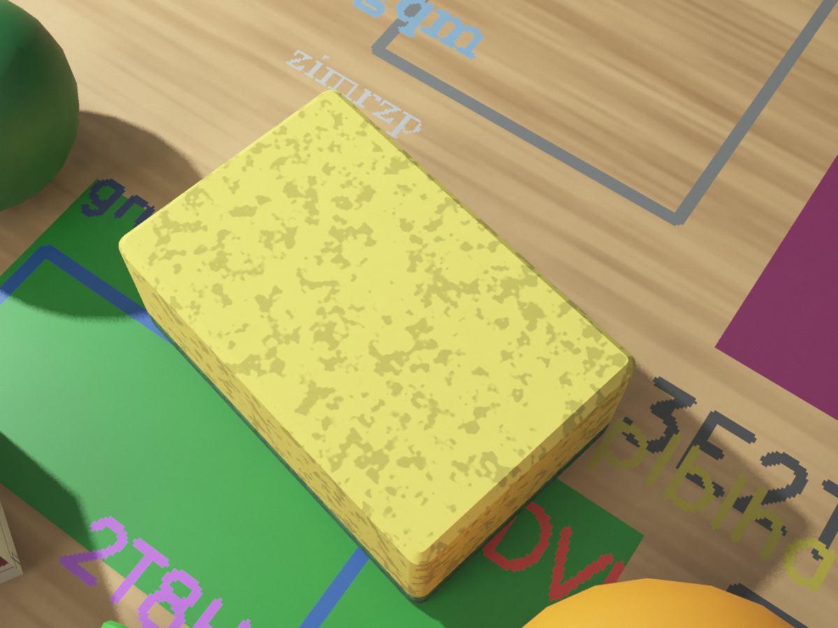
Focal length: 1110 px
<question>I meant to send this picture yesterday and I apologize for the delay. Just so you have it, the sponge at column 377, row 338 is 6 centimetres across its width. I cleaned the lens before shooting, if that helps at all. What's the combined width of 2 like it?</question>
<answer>12 centimetres</answer>
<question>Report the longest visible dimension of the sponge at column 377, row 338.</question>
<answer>8.7 centimetres</answer>
